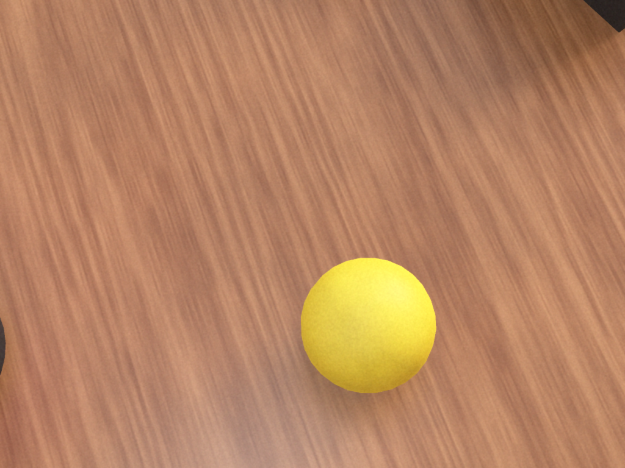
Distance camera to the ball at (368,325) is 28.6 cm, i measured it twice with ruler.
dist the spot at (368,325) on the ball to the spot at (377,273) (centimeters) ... 1.5
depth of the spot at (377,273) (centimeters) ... 29.3
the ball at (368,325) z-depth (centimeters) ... 28.6
